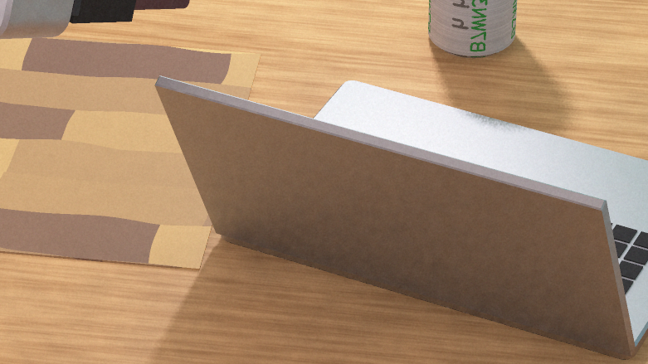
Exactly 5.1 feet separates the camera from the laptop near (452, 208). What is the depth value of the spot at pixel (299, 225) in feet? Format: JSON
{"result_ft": 5.4}
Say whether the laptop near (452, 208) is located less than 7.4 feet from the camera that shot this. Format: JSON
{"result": true}
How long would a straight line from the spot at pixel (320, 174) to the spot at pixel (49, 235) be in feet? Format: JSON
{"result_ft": 0.7}
